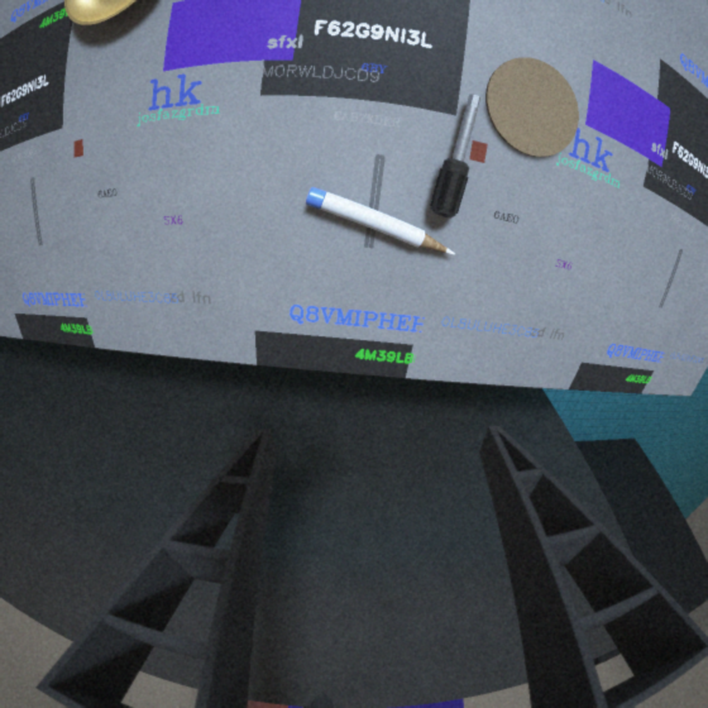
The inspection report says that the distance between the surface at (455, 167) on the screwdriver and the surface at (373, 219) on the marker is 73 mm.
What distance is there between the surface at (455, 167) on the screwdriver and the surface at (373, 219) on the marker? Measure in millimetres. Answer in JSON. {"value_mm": 73}
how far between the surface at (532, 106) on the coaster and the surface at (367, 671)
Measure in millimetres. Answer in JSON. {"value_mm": 615}
